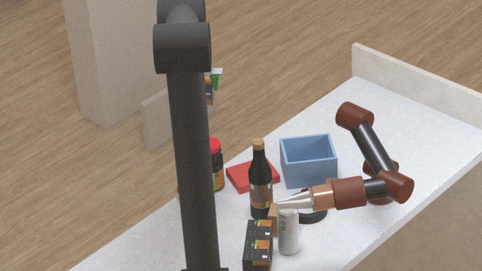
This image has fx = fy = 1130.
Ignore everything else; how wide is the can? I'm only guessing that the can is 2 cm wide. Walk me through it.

Depth ≈ 275.9 cm
Opposite edges: (277, 230), (299, 229)
Size in pixels = √((299 - 277)² + (230 - 229)²) = 22 px
True size = depth × size in pixels / focal length = 275.9 × 22 / 1130 = 5.4 cm
